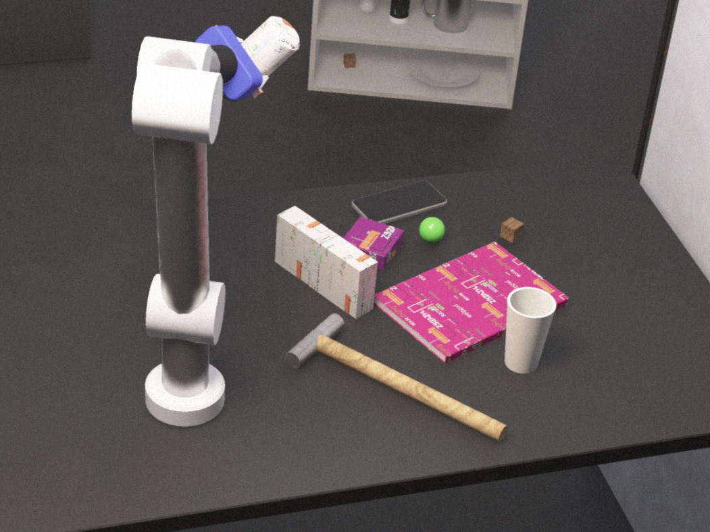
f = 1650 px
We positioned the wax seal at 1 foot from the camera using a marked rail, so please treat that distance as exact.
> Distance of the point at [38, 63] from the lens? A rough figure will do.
14 feet.
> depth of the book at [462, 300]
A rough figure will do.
8 feet.
